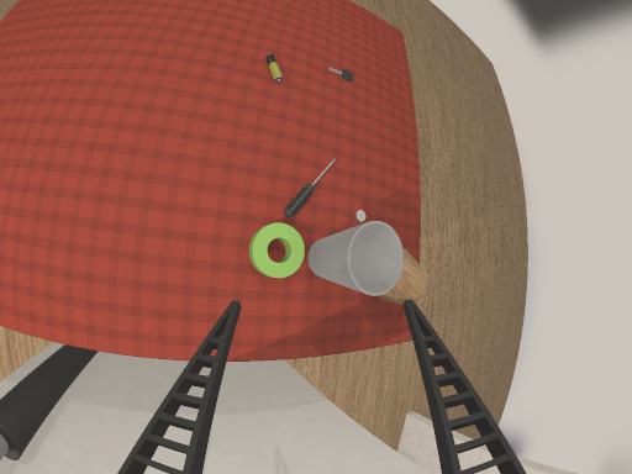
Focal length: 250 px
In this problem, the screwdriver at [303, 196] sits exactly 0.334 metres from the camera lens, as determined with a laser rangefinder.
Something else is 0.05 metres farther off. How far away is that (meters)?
0.384 metres.
